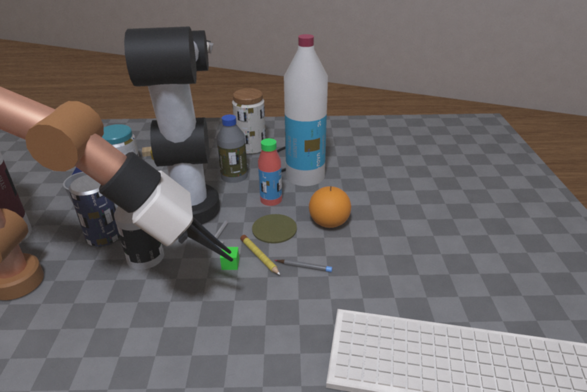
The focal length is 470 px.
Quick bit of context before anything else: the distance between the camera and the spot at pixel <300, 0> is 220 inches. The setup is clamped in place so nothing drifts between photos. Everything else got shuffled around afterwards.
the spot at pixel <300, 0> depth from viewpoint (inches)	220
